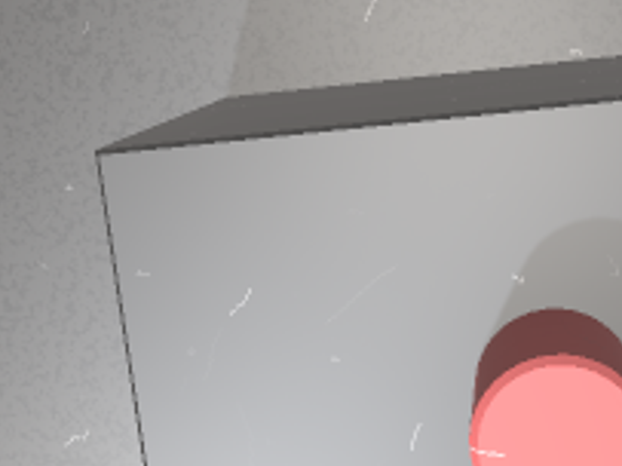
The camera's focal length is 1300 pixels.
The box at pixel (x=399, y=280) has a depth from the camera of 204 mm.
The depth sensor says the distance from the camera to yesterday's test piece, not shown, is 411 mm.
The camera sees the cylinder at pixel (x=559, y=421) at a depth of 176 mm.
